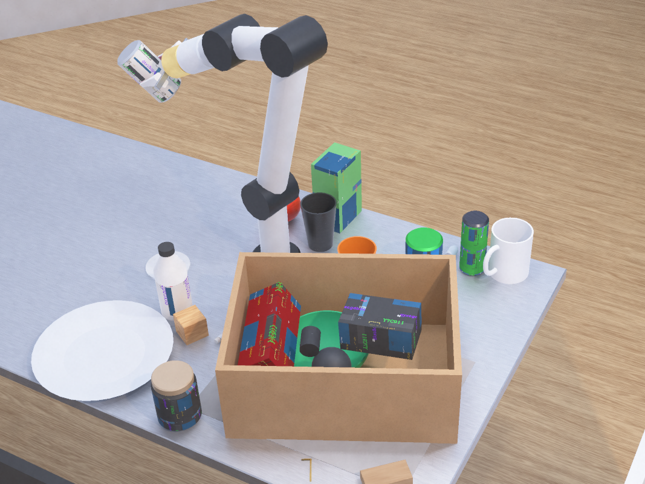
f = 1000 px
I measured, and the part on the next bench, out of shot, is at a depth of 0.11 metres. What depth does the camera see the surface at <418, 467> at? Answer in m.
1.67
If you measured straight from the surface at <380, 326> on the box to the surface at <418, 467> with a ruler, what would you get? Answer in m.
0.24
